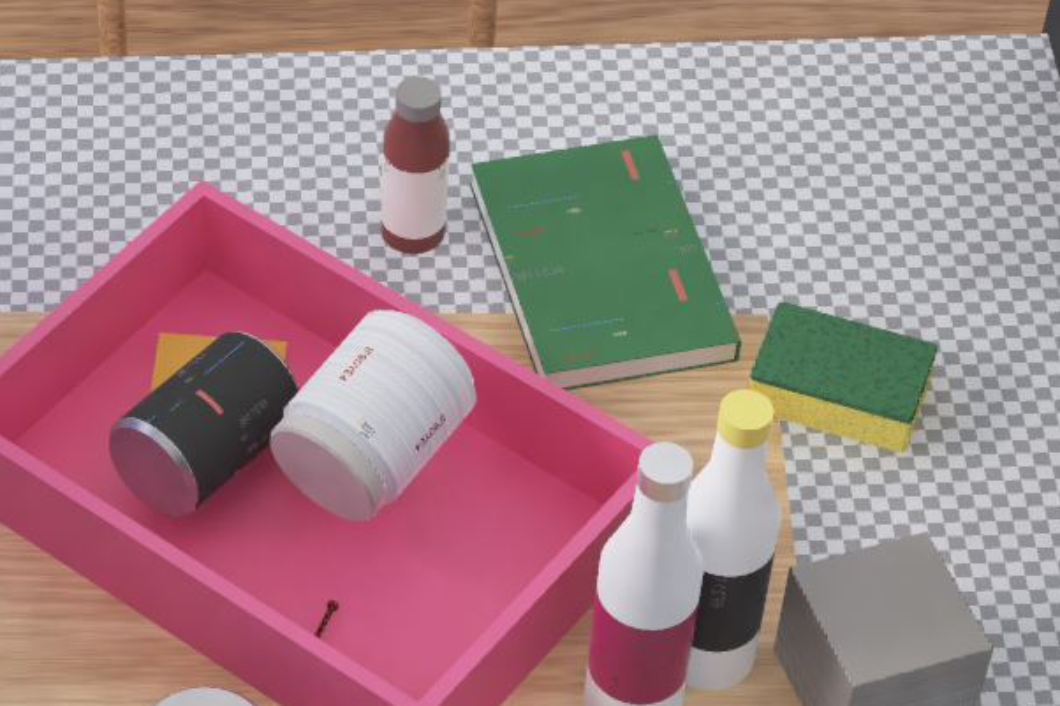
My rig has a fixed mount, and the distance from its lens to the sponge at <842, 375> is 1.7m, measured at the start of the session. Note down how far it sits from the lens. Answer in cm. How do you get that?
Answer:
Depth ≈ 170.0 cm (as stated)
Answer: 170.0 cm
